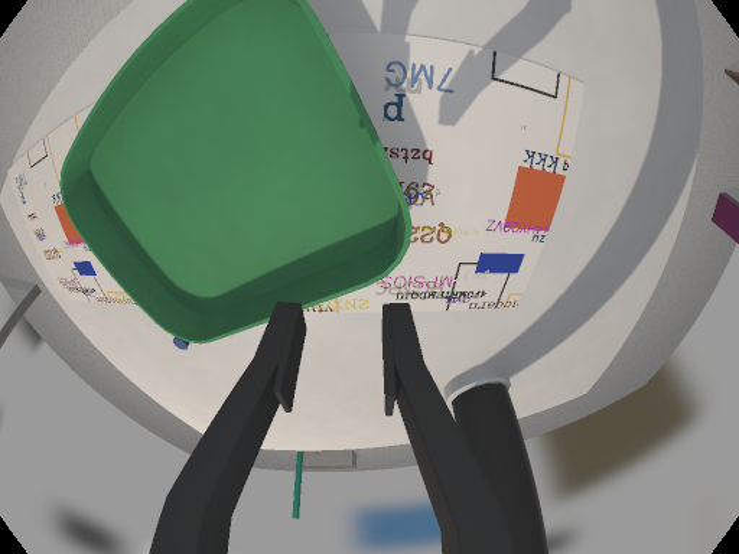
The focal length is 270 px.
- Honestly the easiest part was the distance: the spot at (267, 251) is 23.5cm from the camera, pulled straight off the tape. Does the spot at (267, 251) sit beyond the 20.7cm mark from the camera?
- Yes.
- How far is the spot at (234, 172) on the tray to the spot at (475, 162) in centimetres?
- Around 19.1cm.
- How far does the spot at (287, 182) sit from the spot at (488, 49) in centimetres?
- Around 18.5cm.
